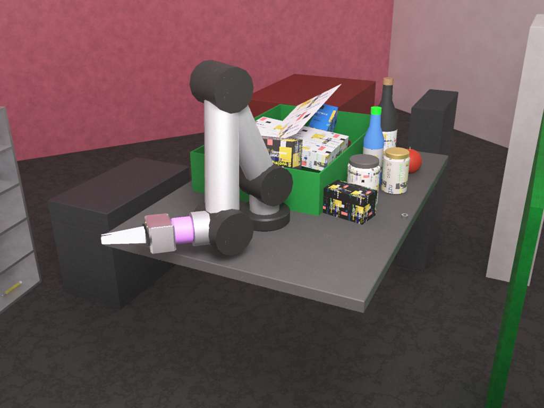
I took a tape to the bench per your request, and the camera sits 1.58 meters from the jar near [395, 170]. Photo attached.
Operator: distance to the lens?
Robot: 1.58 meters
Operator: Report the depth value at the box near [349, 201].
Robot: 1.44 meters
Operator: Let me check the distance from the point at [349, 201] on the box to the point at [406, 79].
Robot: 4.62 meters
